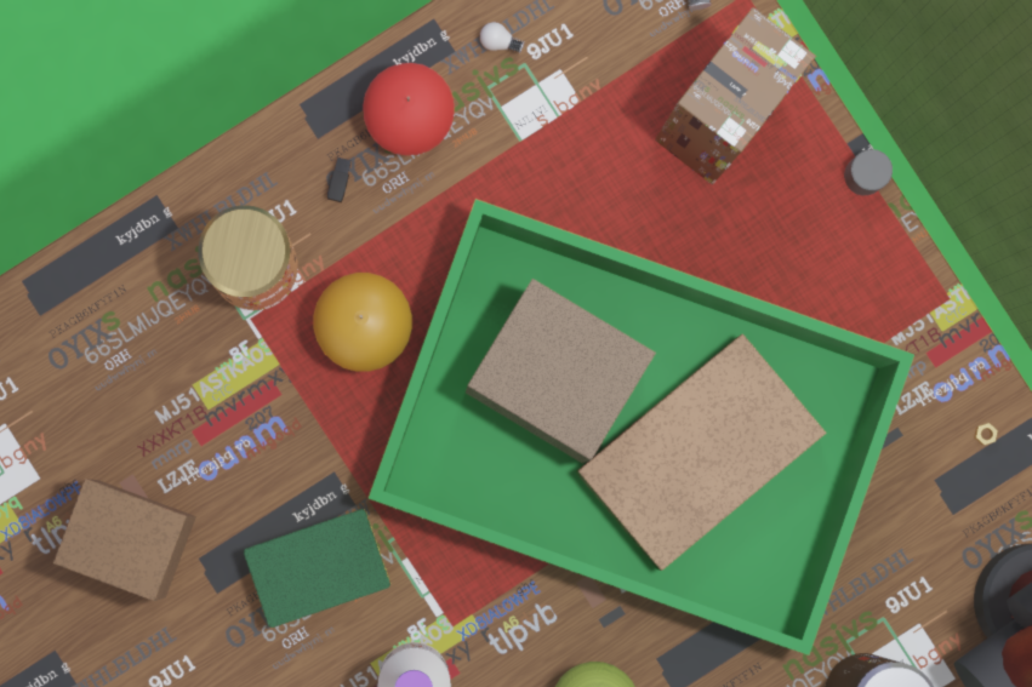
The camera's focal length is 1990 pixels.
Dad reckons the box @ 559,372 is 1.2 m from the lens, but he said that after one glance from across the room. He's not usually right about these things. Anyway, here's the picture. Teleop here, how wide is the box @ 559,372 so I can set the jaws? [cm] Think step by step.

Distance ≈ 160.6 cm
Edges: (499, 335), (620, 408)
Size in the image = √((620 - 499)² + (408 - 335)²) = 141 px
Actual size = distance × size in the image / focal length = 160.6 × 141 / 1990 = 11.4 cm
